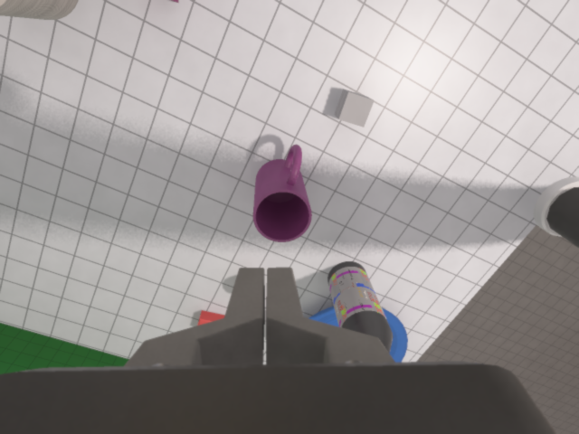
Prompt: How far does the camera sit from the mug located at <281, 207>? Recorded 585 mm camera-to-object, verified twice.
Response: 585 mm

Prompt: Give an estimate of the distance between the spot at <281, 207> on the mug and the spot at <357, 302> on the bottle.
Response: 193 mm

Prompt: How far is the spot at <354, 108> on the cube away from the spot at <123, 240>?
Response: 441 mm

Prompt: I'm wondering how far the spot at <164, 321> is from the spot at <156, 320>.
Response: 14 mm

